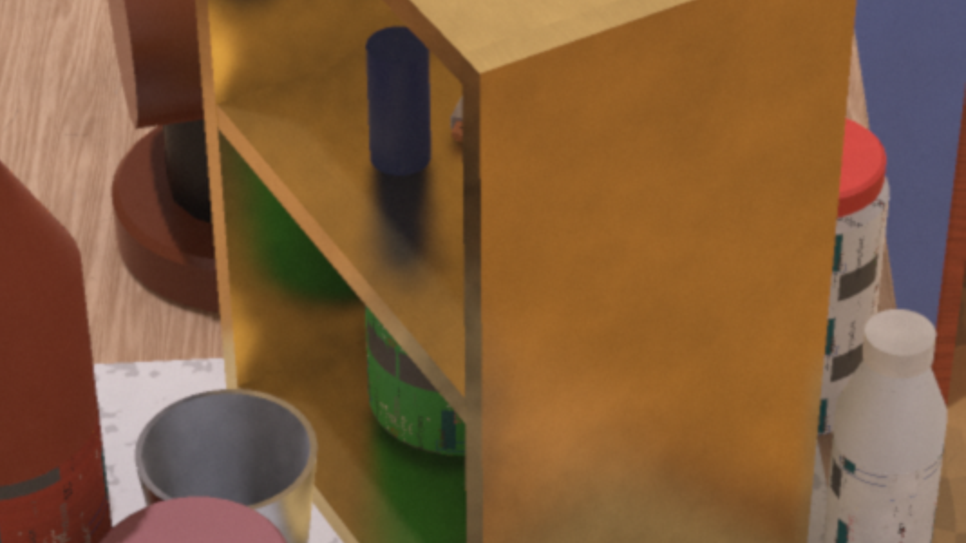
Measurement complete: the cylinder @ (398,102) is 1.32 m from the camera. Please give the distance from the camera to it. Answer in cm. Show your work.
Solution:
Depth = 132.0 cm (from the question)
Answer: 132.0 cm
